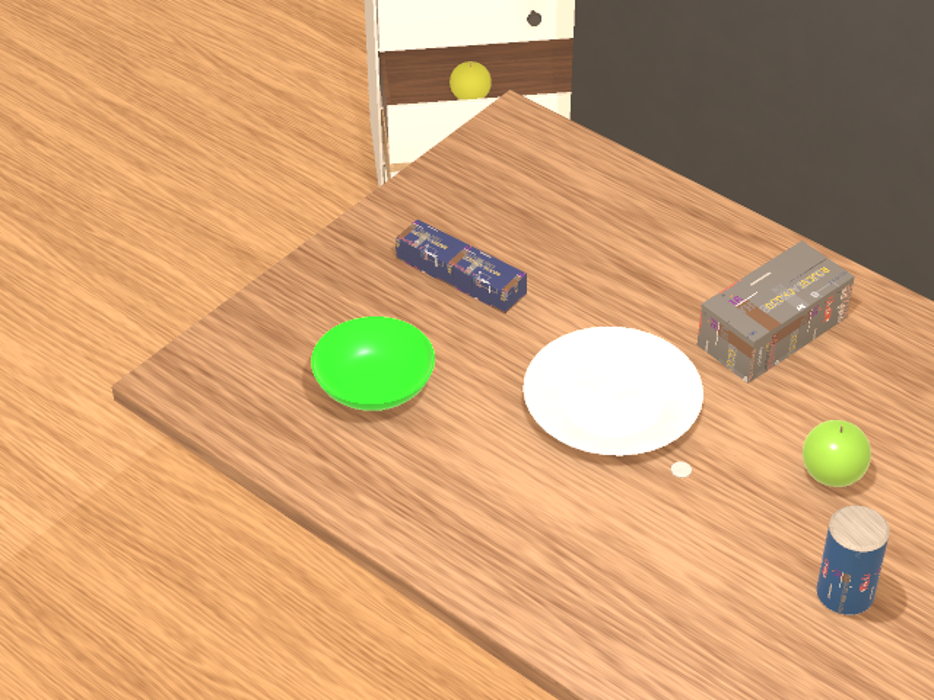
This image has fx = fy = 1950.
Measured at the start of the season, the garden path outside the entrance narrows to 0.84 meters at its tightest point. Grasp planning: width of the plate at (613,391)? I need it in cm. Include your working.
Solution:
Distance ≈ 244.0 cm
Edge pixels: (524, 390), (702, 390)
Size in the image = 702 − 524 = 178 px
True size = distance × size in the image / focal length = 244.0 × 178 / 1950 = 22.3 cm
